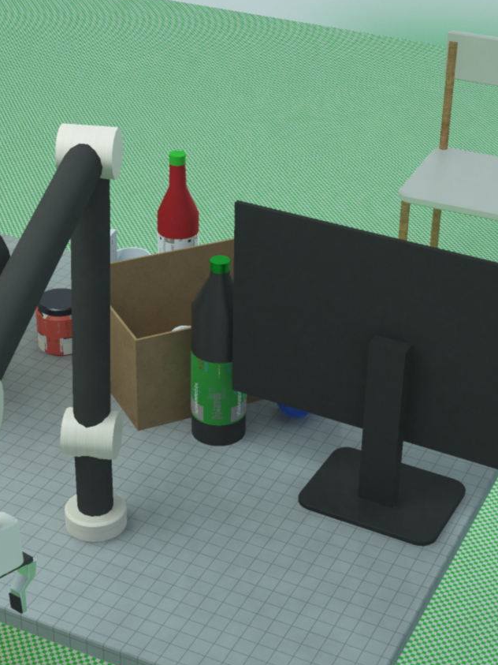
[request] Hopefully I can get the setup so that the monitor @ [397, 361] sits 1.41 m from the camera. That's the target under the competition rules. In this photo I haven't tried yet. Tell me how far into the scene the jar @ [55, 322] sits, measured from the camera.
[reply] 2.36 m.
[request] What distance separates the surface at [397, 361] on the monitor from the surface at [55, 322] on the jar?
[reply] 0.71 m.
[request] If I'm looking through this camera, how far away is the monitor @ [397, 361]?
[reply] 1.91 m.
